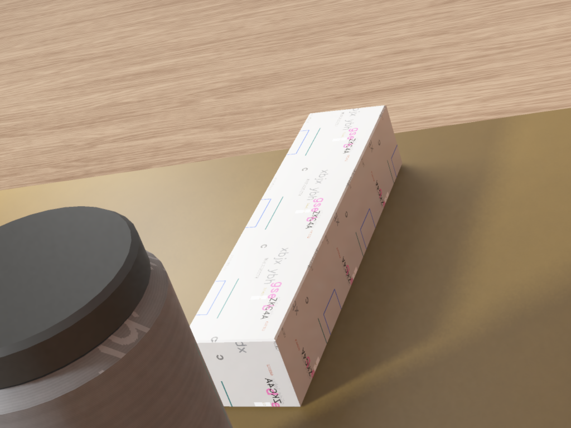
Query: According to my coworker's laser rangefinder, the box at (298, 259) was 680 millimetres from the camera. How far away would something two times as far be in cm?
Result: It works out to 136 centimetres.
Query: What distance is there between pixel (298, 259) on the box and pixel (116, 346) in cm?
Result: 24 centimetres
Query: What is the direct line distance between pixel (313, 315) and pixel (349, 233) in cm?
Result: I get 8 centimetres.
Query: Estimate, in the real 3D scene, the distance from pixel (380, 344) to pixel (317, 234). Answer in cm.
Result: 7.7 centimetres
